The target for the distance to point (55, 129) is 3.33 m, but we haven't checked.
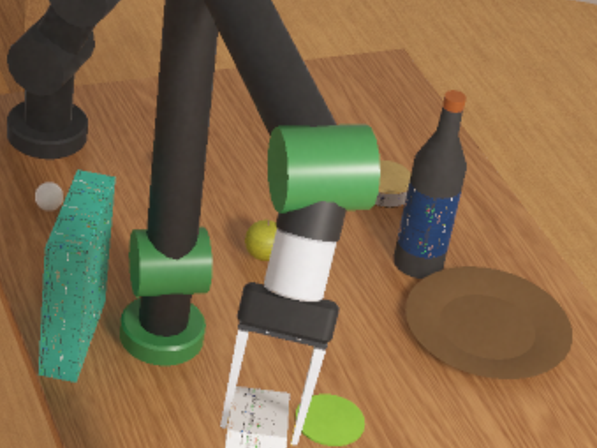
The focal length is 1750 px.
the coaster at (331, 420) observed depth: 2.34 m.
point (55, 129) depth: 2.71 m.
